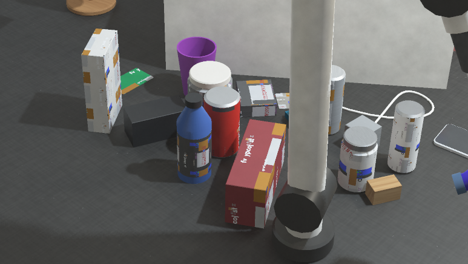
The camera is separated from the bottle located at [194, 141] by 1.5 metres.
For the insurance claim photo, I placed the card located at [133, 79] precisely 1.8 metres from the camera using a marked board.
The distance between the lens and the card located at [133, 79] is 1.8 metres.
